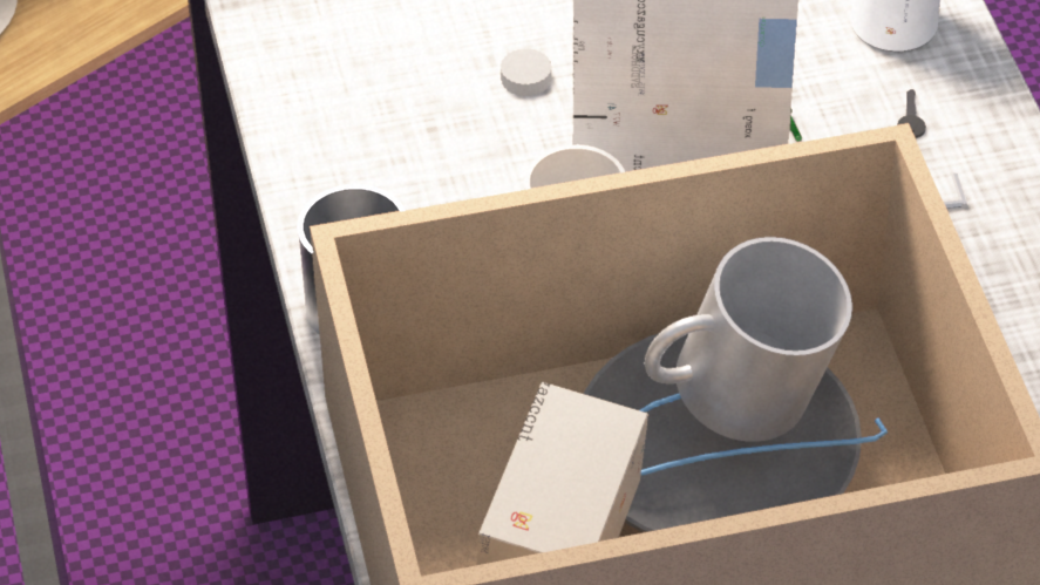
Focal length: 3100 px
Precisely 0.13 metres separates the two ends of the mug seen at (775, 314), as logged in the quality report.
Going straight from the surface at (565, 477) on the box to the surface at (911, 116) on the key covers 0.51 metres.
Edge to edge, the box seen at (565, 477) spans 0.08 metres.
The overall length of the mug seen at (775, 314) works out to 0.13 metres.
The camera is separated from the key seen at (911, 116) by 2.25 metres.
